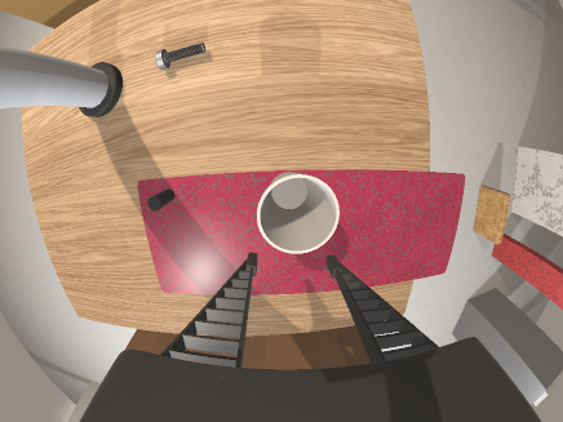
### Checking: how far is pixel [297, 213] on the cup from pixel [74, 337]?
roughly 2.558 m

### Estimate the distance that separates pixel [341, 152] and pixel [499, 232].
roughly 1.336 m

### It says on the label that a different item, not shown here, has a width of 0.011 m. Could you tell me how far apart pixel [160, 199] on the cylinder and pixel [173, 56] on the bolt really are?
roughly 0.194 m

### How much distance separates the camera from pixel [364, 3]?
roughly 0.233 m

